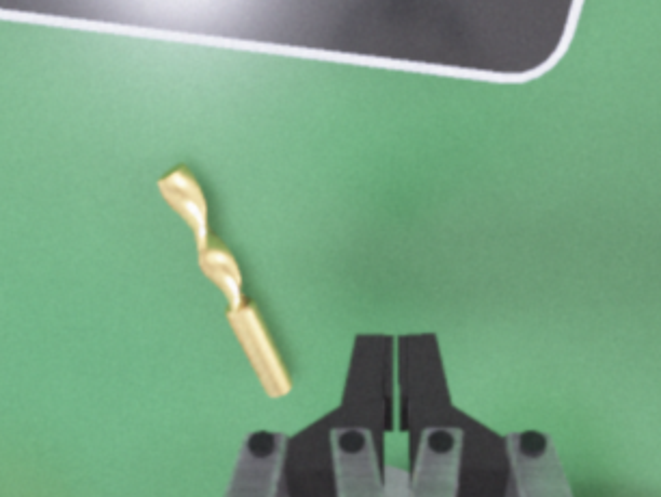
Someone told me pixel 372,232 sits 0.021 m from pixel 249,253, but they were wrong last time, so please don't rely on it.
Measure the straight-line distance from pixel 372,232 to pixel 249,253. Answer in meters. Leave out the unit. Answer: 0.031
